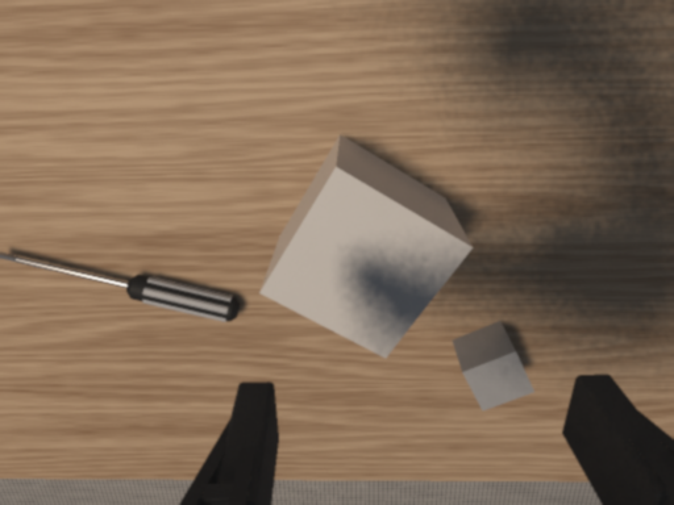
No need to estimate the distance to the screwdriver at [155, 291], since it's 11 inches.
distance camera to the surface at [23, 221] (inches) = 11
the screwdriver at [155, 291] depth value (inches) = 11
